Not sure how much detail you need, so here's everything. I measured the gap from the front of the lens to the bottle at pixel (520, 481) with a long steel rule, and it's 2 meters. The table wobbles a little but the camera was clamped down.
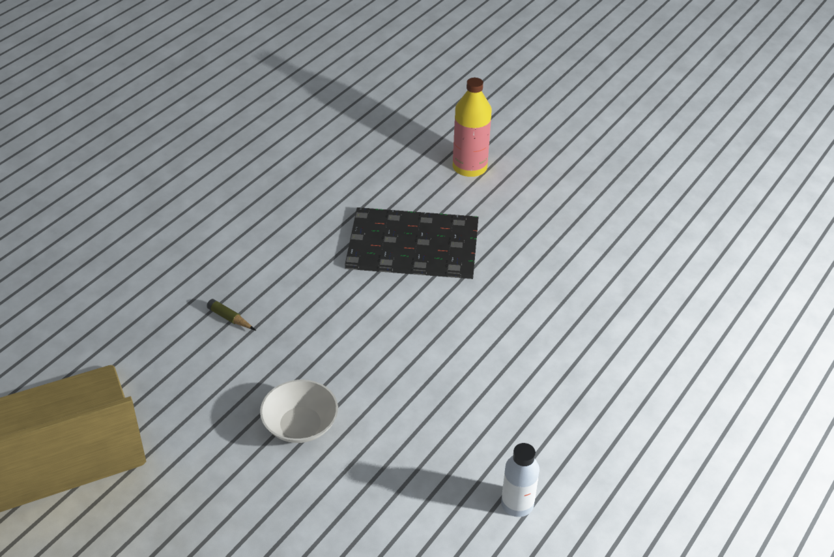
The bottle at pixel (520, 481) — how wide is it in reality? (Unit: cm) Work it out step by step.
Distance = 200.0 cm (as stated)
Edge pixels: (503, 477), (537, 482)
Apparent span = sqrt((537 - 503)^2 + (482 - 477)^2) = 34 px
Focal length ≈ 1120 px
True span = distance * apparent span / focal length = 200.0 * 34 / 1120 = 6.1 cm
